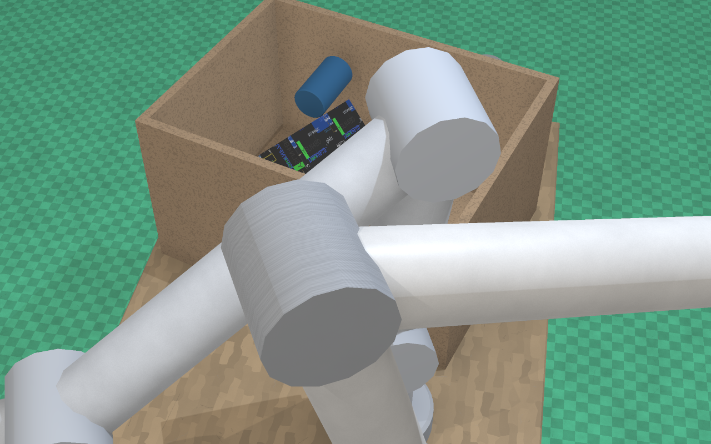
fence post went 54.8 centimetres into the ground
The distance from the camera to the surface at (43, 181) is 244.8 centimetres.
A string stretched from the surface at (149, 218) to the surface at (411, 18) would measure 106.6 centimetres.
